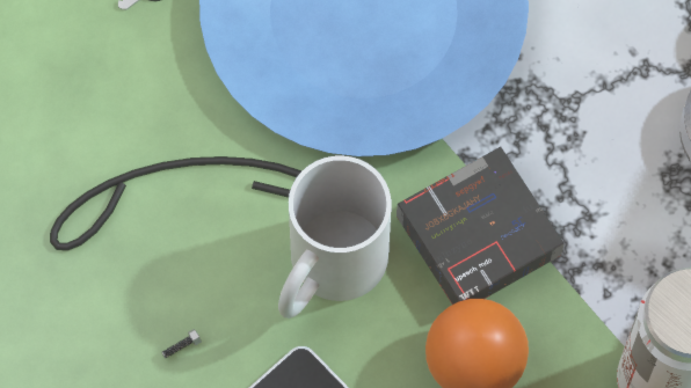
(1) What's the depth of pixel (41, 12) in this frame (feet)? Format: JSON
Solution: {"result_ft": 6.1}
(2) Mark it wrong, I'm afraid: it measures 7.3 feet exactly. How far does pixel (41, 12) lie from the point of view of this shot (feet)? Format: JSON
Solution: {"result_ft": 7.3}
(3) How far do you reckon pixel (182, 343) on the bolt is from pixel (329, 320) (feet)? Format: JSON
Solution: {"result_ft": 0.4}
